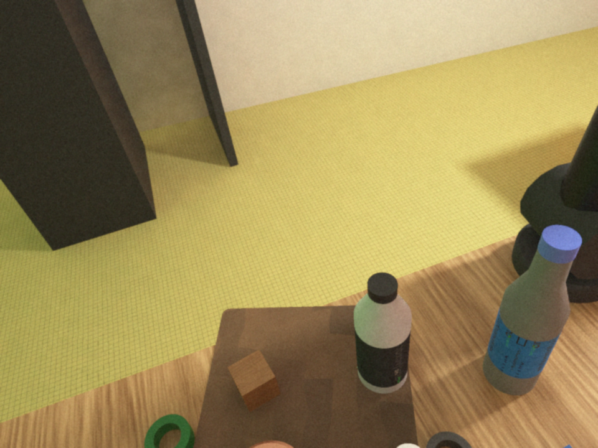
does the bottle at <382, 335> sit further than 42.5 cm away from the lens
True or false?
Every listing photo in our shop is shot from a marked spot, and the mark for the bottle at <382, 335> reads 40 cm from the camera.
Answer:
false
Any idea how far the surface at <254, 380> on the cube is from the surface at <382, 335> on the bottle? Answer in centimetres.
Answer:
14.7 cm
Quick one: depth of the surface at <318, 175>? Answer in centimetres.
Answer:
182.7 cm
